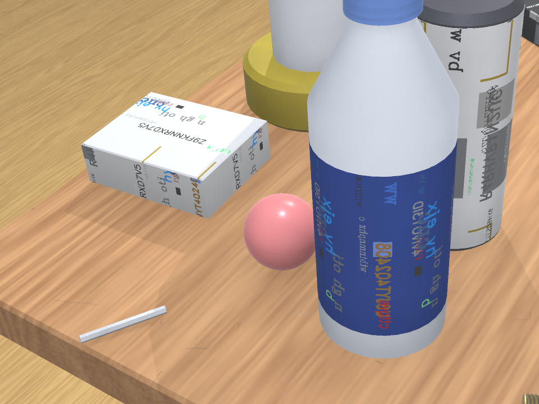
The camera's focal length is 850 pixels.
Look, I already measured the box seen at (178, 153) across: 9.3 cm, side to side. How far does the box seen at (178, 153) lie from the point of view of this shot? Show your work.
True size ≈ 9.3 cm (your figure)
Endpoints: (94, 134), (253, 173)
Size in pixels = sqrt((253 - 94)^2 + (173 - 134)^2) = 164 px
Depth = focal length * true size / size in pixels = 850 * 9.3 / 164 = 48.2 cm
